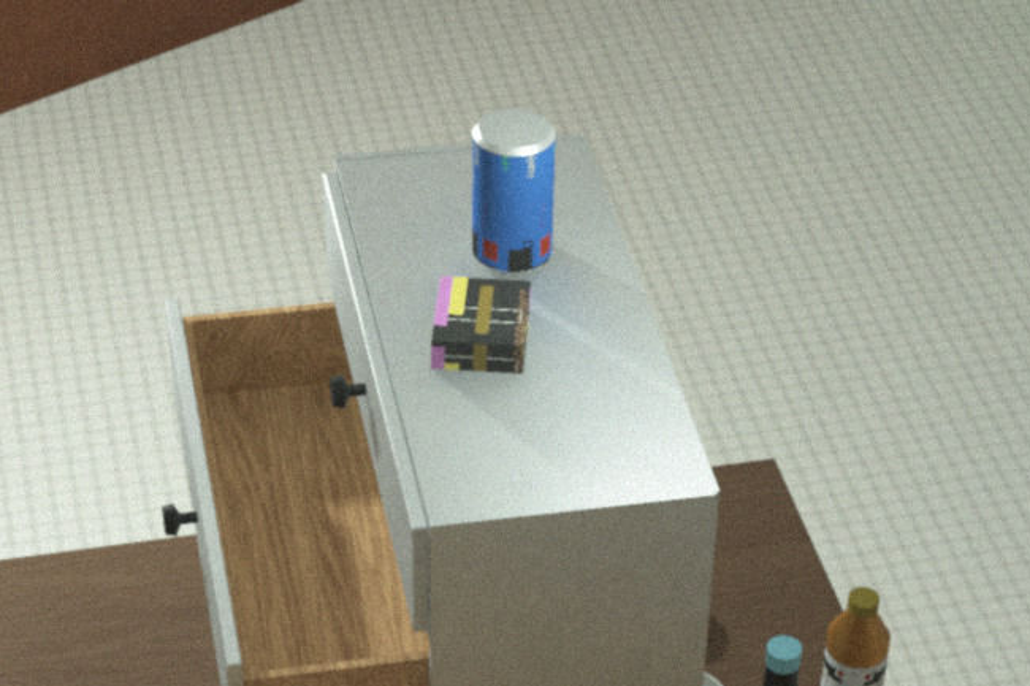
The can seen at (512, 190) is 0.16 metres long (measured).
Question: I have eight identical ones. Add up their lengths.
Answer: 1.28 metres.

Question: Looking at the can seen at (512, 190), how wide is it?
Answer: 0.08 metres.

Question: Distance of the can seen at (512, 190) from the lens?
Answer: 2.67 metres.

